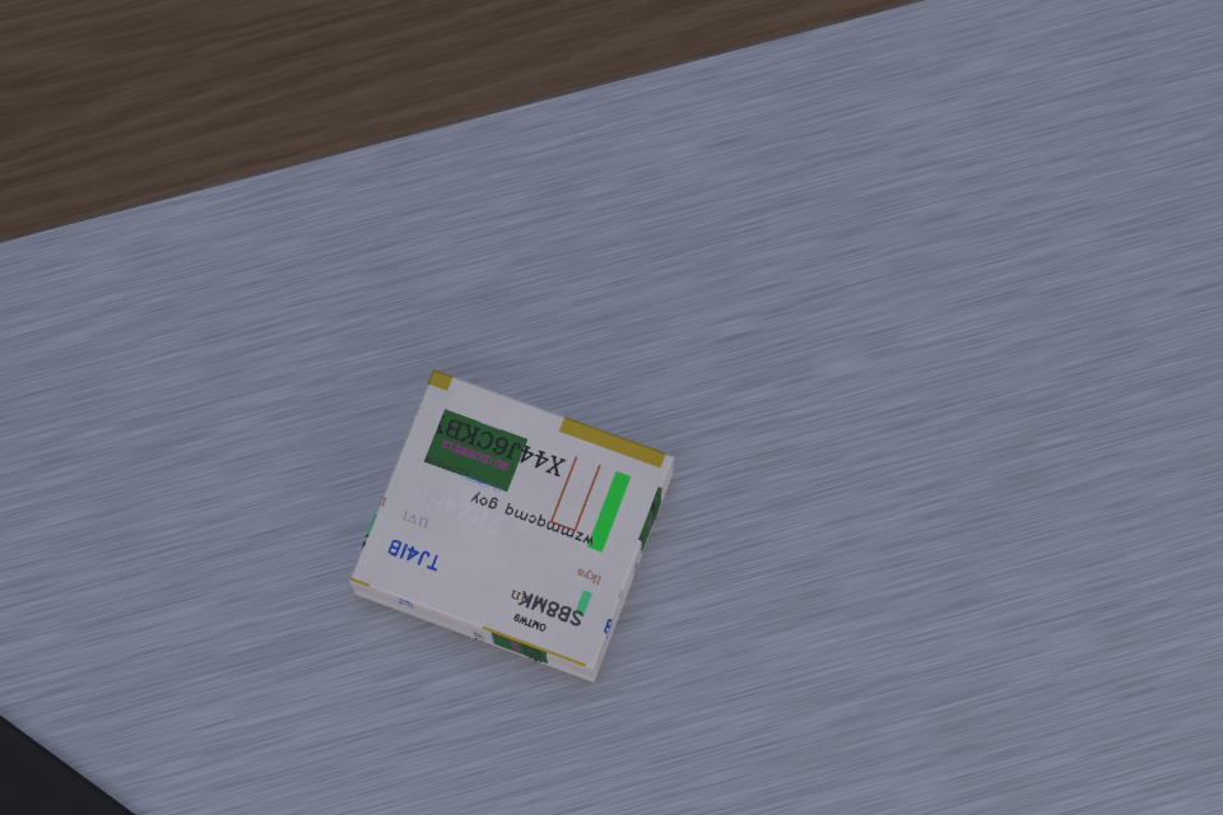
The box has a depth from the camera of 99.3 cm.
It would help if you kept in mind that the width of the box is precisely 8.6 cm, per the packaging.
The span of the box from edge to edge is 8.6 cm.
